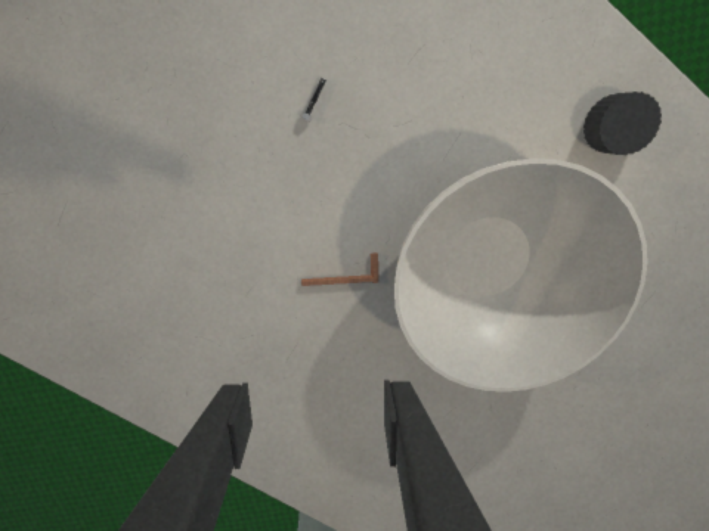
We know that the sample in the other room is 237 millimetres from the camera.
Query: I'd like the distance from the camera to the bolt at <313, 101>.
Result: 298 millimetres
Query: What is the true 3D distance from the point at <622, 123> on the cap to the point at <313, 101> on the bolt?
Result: 215 millimetres
